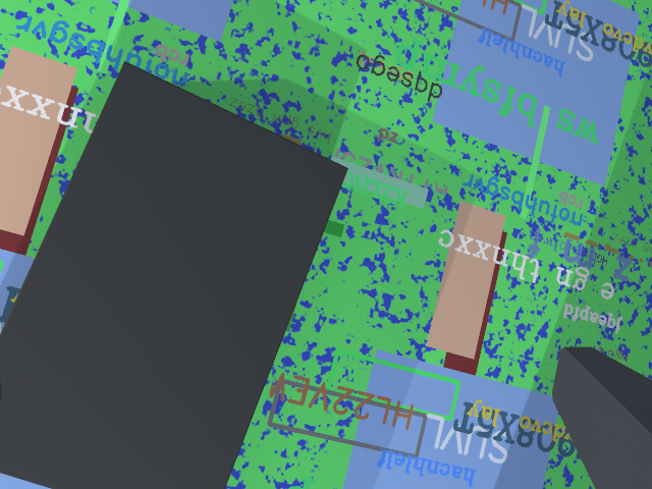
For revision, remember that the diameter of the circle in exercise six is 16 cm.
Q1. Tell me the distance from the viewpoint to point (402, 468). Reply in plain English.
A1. Looks like 35.3 cm.

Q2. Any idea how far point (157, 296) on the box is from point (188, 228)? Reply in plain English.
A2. 3.3 cm or so.

